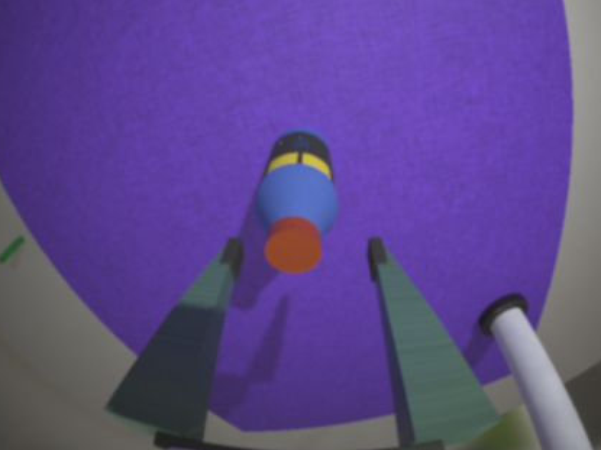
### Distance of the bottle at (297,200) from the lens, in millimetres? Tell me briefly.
About 172 mm.

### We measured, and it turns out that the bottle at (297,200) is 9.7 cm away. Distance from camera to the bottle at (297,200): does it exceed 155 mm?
no

